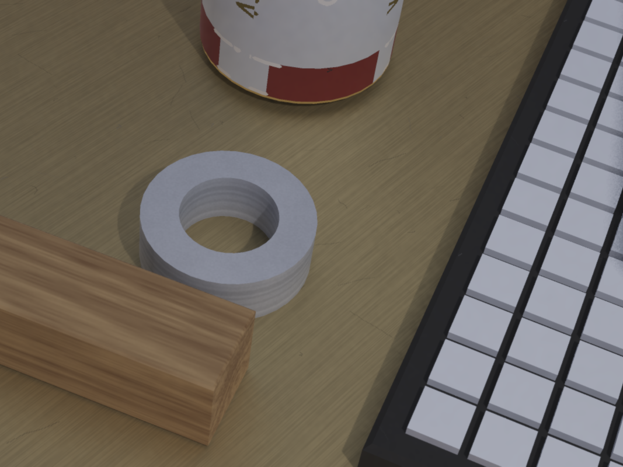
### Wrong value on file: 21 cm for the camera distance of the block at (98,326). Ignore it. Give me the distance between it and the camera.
Around 36 cm

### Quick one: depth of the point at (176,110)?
Around 46.2 cm

